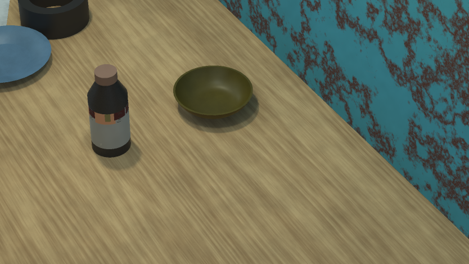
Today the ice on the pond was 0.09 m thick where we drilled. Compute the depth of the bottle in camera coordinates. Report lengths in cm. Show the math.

Real size ≈ 5.2 cm
Edge pixels: (89, 112), (128, 109)
Size in pixels = sqrt((128 - 89)^2 + (112 - 109)^2) = 39 px
Focal length ≈ 1160 px
Depth = focal length * real size / size in pixels = 1160 * 5.2 / 39 = 154.7 cm
